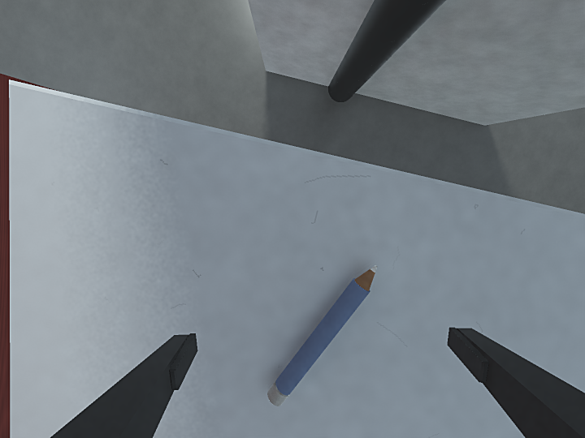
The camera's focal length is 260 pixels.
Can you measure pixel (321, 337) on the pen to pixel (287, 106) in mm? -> 901 millimetres.
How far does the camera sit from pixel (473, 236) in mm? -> 134 millimetres.
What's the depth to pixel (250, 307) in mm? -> 141 millimetres.
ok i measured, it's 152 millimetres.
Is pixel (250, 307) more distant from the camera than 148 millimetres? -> Yep.
